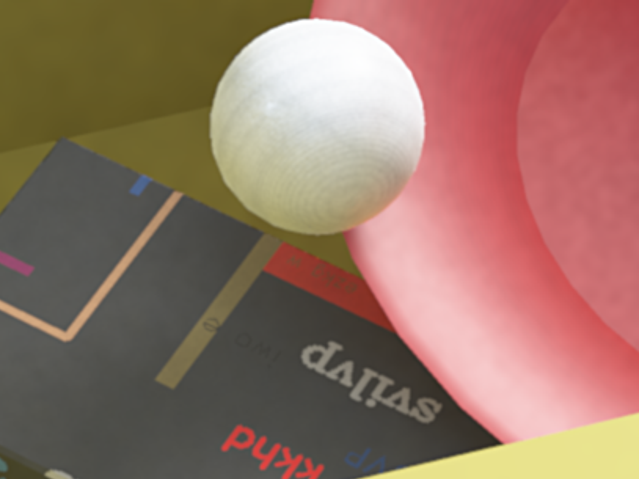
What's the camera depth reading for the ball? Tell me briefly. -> Depth: 65 cm.
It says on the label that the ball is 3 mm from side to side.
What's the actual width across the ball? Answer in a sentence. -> I think there's been a mix-up: it looks like 3 cm, not 3 mm.
